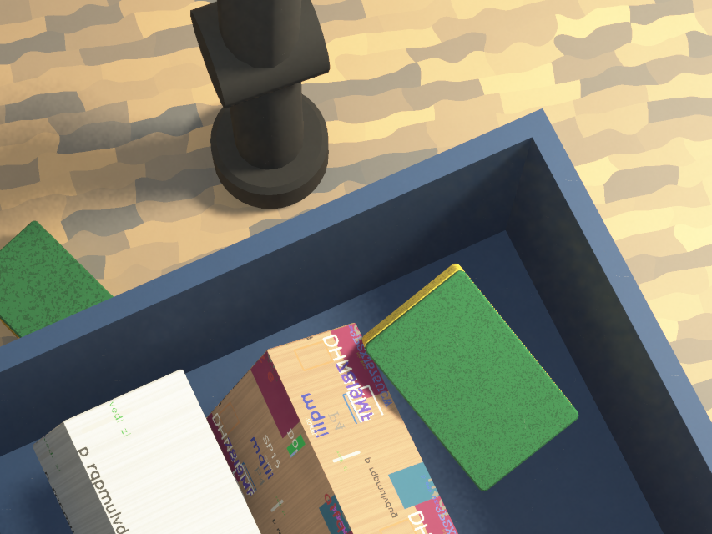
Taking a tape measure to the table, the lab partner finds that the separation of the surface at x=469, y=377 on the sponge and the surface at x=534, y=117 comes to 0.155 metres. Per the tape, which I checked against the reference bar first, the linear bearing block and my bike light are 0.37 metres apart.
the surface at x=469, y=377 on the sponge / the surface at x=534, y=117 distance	0.155 metres.
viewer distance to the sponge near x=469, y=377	0.987 metres.
